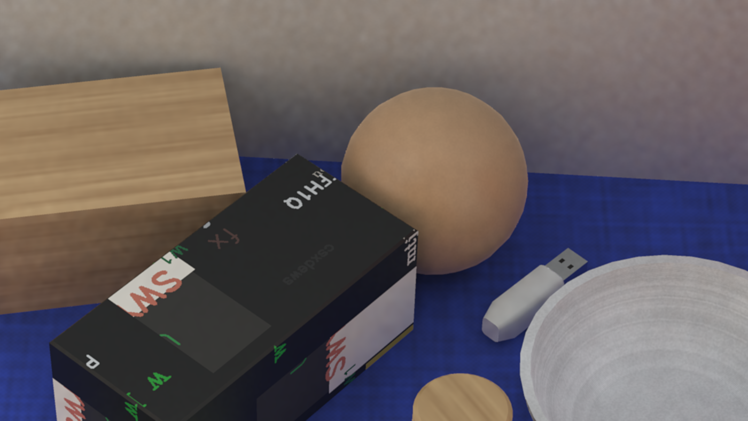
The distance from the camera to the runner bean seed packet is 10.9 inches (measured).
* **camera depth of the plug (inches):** 29.4
